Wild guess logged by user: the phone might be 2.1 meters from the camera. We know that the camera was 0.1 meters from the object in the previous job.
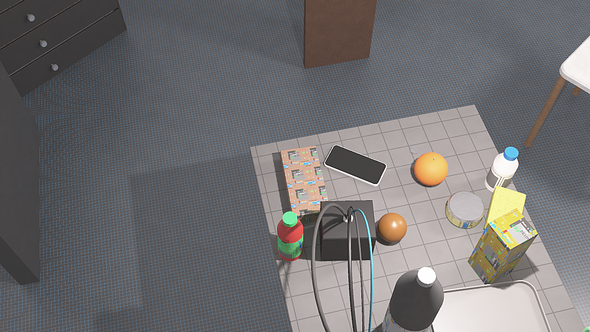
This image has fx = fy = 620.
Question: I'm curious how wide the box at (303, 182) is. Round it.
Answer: Approx. 0.1 meters.

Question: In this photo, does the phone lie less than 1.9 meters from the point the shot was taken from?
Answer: Yes.

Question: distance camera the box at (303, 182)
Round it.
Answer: Approx. 1.5 meters.

